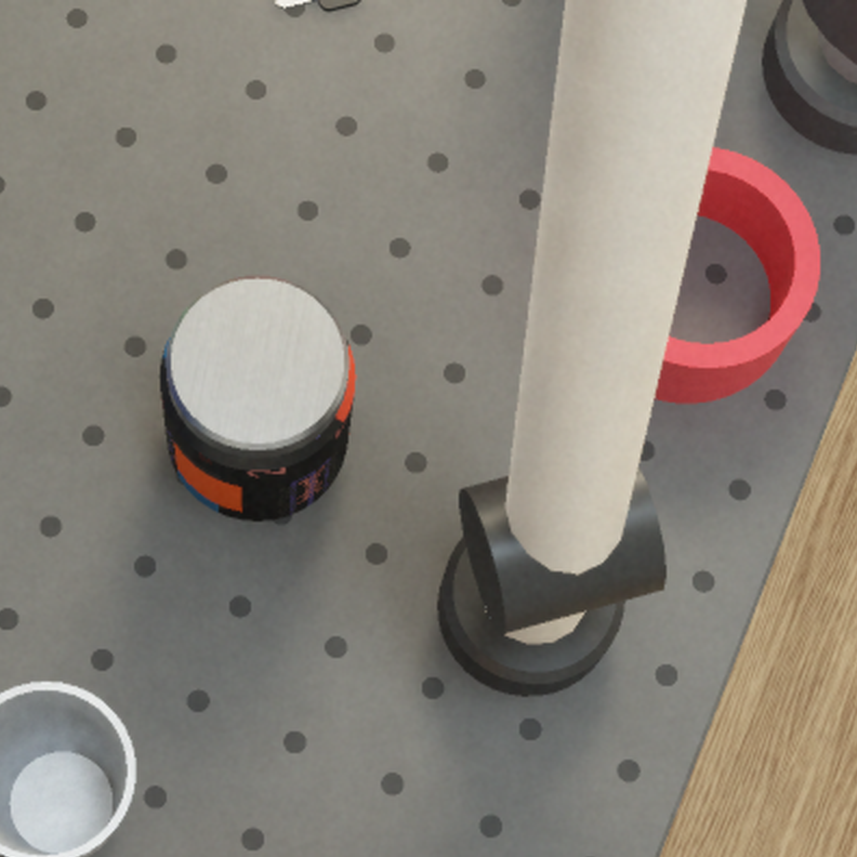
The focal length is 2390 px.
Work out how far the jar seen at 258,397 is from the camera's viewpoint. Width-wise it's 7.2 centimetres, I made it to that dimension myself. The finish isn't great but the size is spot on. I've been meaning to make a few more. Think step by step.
True size = 7.2 cm (your figure)
Opposite edges: (163, 398), (351, 398)
Size in pixels = 351 - 163 = 188 px
Distance from the camera = focal length * true size / size in pixels = 2390 * 7.2 / 188 = 91.5 cm
